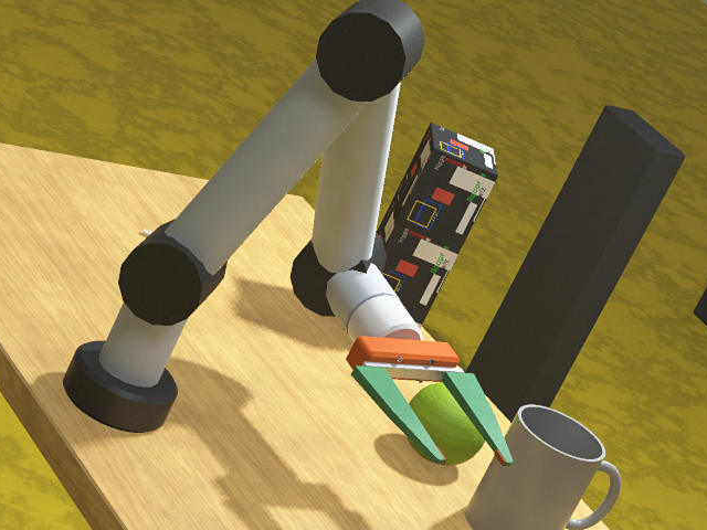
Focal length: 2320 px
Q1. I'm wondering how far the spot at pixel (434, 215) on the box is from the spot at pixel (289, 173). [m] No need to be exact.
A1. Just about 0.4 metres.

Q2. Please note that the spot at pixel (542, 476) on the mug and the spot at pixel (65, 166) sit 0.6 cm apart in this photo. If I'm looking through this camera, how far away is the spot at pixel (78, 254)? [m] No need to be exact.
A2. That's 2.1 metres.

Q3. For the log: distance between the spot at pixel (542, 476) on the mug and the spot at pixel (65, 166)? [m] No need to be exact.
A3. 0.6 cm can't be right. It looks like about 0.6 metres.

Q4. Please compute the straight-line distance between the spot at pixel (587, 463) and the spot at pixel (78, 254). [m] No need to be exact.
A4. It's about 0.5 metres.

